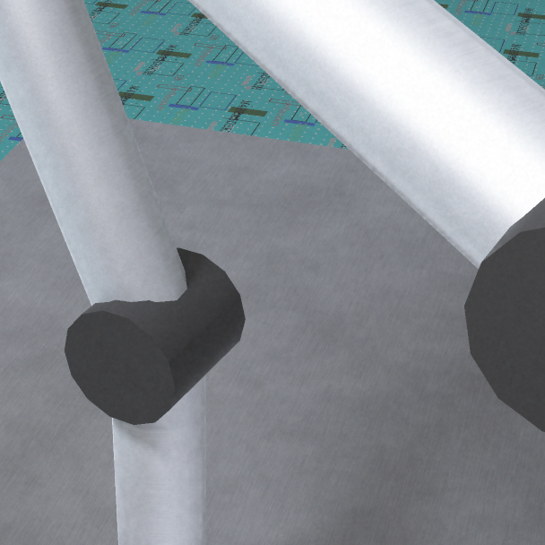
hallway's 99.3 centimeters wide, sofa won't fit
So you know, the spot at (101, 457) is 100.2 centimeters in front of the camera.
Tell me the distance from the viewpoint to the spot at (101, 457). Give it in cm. 100.2 centimeters
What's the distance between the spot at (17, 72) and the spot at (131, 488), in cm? approx. 24.5 centimeters
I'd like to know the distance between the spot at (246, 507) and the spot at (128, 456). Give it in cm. approx. 23 centimeters
